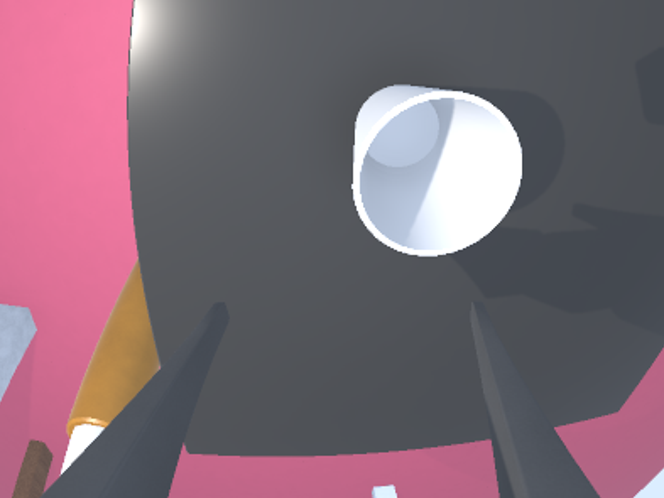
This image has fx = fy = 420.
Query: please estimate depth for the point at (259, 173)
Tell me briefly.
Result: Somewhere near 26.7 cm.
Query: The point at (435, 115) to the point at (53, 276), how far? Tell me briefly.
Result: Approximately 153.8 cm.
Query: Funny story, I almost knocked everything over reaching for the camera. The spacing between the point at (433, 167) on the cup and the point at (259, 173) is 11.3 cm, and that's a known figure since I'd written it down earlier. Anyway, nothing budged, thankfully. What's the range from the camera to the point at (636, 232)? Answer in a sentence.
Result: It's 32.2 cm away.
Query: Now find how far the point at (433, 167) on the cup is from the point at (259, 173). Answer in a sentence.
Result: The stated value is 11.3 cm.
